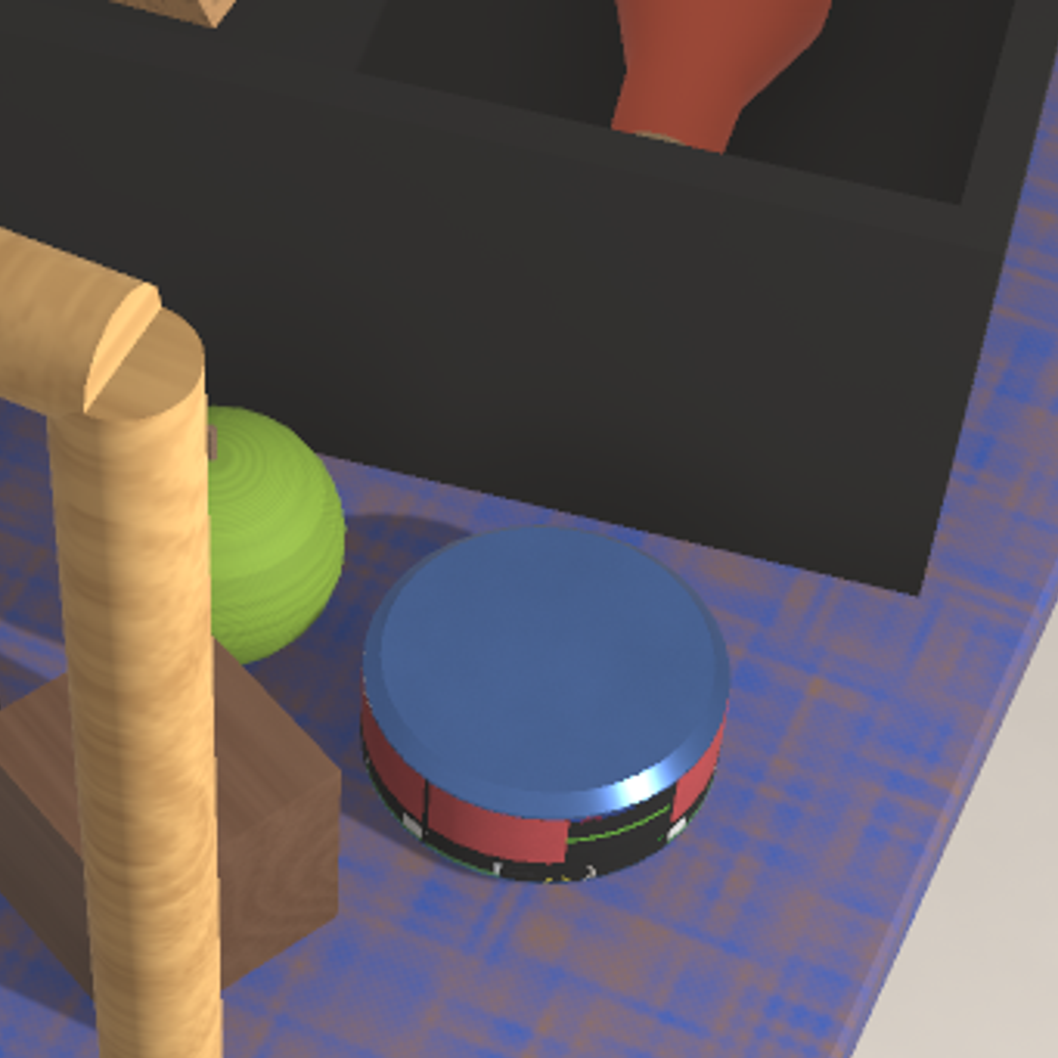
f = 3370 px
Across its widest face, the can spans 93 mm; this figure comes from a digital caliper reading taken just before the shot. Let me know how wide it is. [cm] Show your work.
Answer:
Real span ~ 9.3 cm (from the question)
So the width is 9.3 cm.
